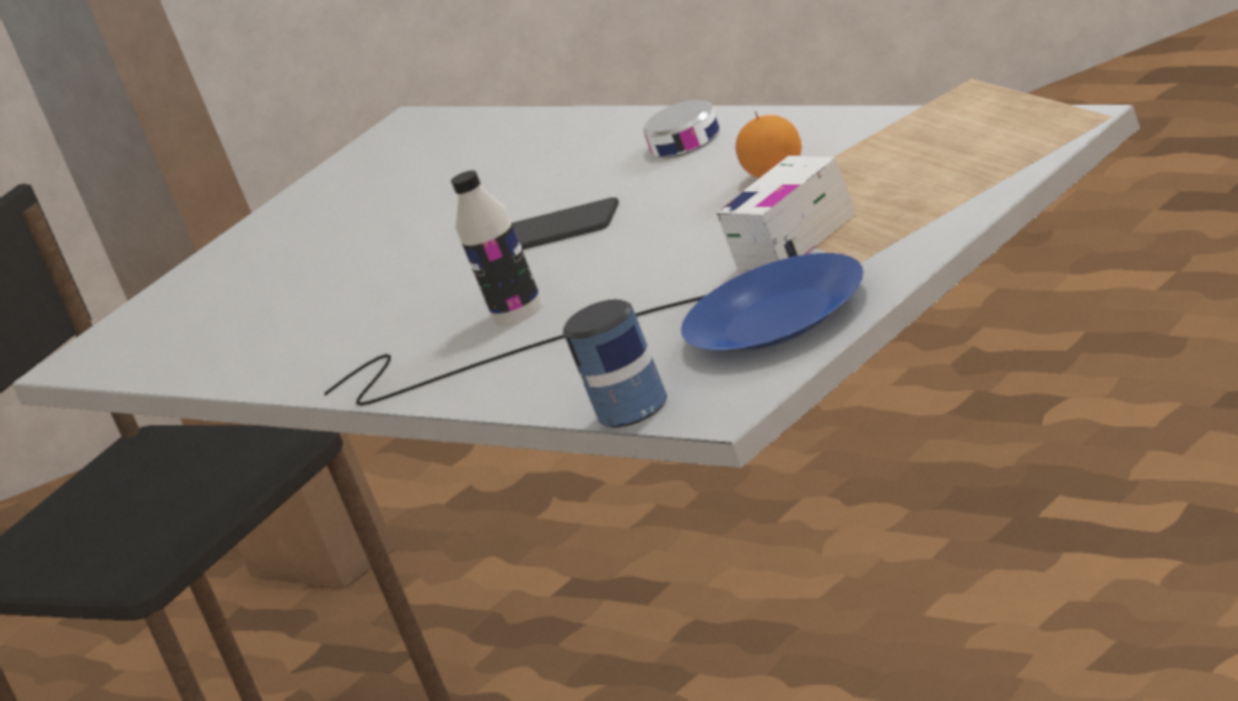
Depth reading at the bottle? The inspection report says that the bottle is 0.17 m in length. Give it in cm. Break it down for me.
True size ≈ 17.0 cm (as stated)
Opposite edges: (462, 172), (521, 320)
Size in the image = √((521 − 462)² + (320 − 172)²) = 159 px
Focal length ≈ 4030 px
Distance = focal length × true size ÷ size in the image = 4030 × 17.0 ÷ 159 = 430.9 cm
